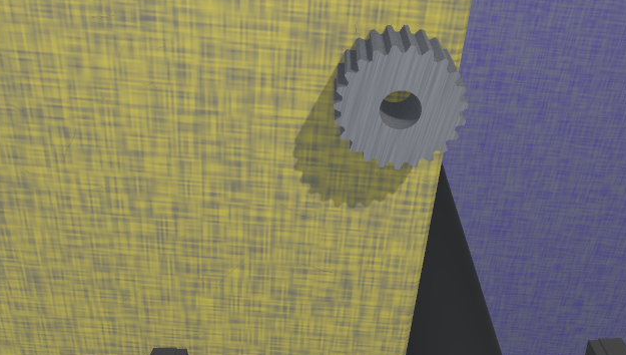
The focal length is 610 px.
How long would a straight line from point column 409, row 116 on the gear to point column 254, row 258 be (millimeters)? Roughly 95 mm.
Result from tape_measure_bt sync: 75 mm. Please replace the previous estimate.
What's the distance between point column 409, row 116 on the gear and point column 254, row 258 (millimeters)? 75 mm.
